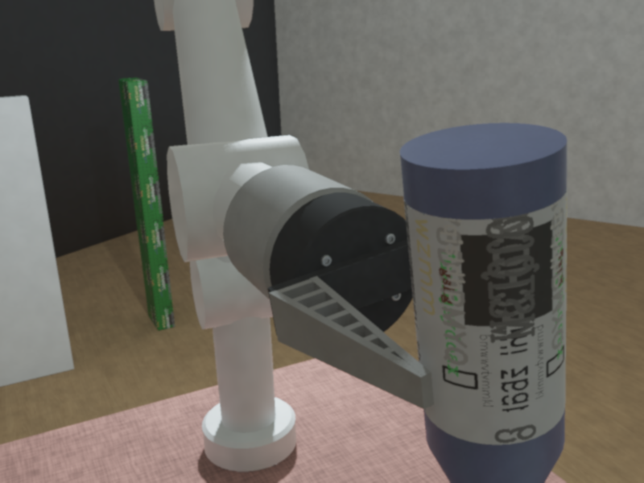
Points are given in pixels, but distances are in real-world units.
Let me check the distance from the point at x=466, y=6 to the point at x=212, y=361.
256.9 centimeters
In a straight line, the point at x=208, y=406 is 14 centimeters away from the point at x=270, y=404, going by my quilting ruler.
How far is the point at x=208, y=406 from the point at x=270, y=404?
14 centimeters
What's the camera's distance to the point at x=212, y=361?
235.2 centimeters
